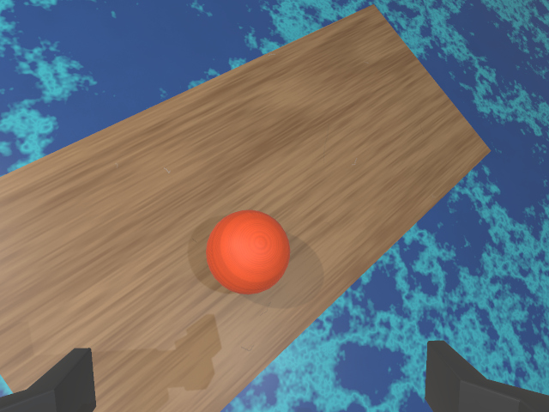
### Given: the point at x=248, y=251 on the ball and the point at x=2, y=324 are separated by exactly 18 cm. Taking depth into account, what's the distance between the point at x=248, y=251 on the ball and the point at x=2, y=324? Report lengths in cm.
18 cm

